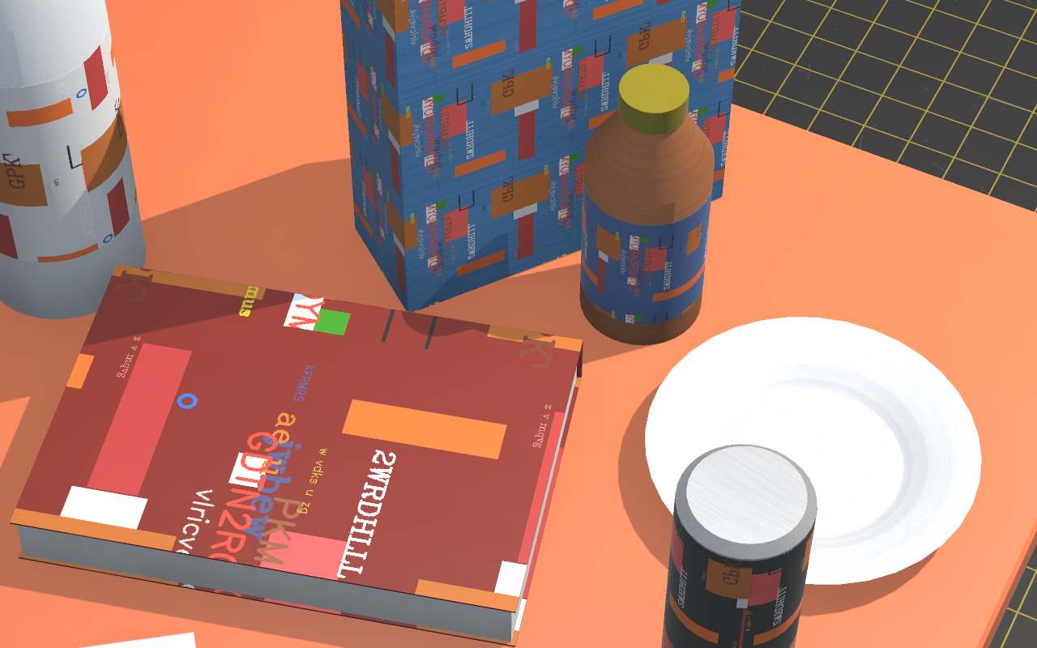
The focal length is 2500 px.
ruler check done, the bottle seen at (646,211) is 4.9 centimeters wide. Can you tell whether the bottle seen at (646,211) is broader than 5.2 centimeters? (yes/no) no
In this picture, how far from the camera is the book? 94.9 centimeters.
